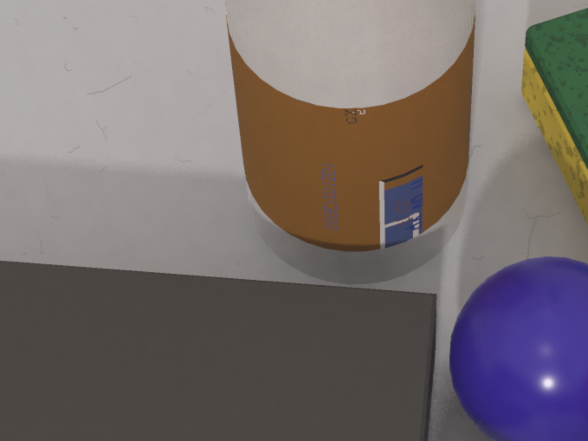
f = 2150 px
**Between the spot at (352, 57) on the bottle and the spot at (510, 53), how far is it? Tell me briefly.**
About 113 mm, straight-line.

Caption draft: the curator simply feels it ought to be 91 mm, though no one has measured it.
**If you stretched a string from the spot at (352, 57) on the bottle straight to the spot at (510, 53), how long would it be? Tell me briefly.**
113 mm or so.

